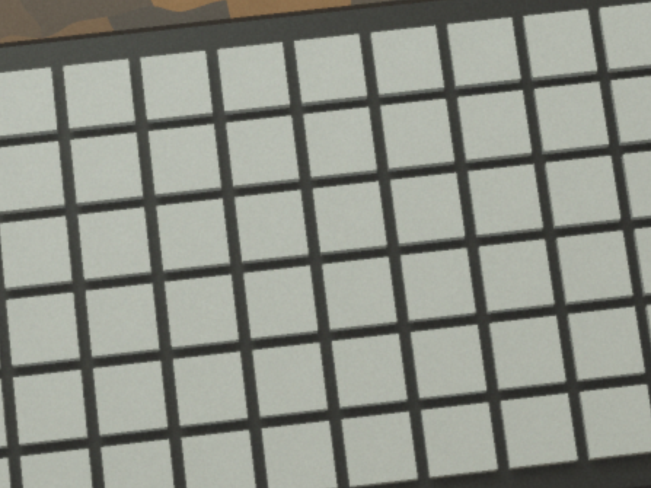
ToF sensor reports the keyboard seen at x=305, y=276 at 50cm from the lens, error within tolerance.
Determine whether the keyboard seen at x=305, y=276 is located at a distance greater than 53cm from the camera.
Nope

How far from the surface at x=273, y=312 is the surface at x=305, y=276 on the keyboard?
Straight line: 1cm.

